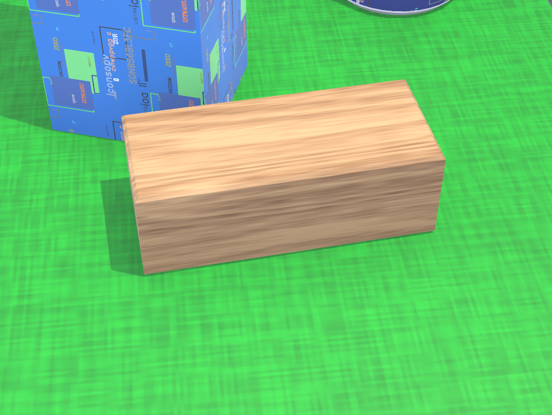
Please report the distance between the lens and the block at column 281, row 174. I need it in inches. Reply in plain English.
Roughly 15.2 inches.

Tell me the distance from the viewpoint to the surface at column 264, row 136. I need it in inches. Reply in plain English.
Close to 15.9 inches.

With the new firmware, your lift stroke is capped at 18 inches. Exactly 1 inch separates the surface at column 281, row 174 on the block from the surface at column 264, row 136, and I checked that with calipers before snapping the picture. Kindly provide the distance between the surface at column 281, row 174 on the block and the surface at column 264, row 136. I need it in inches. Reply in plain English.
Straight line: 1 inch.

